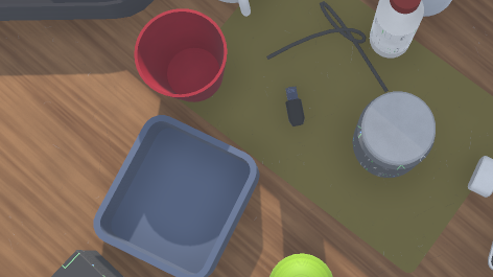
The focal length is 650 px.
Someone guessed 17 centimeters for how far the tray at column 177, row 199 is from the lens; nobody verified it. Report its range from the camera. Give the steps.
Physical size ≈ 13.2 cm
Edge pixels: (120, 169), (235, 227)
Size in pixels = √((235 - 120)² + (227 - 169)²) = 129 px
Depth = focal length · physical size / size in pixels = 650 · 13.2 / 129 = 66.5 cm
